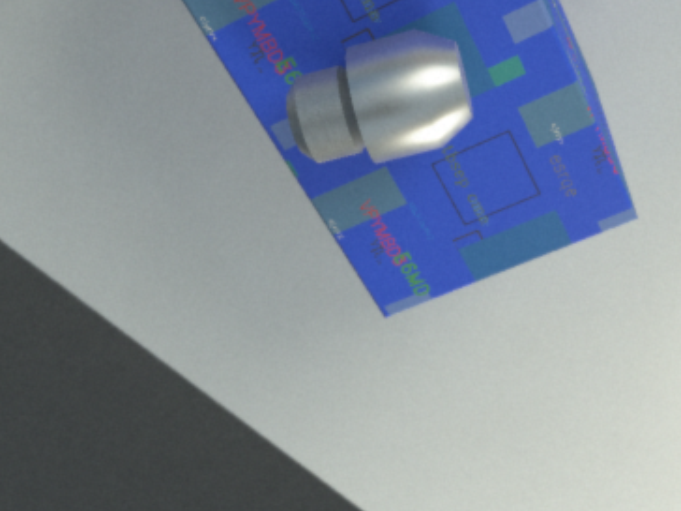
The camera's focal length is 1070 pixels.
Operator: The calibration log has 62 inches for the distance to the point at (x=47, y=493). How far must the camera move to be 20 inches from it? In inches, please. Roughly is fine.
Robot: 42 inches
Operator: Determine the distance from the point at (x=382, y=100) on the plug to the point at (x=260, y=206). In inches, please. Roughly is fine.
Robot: 5 inches
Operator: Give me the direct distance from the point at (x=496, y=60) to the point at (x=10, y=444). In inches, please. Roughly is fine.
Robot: 56 inches
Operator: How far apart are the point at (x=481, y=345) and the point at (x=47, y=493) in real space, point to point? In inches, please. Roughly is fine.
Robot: 53 inches
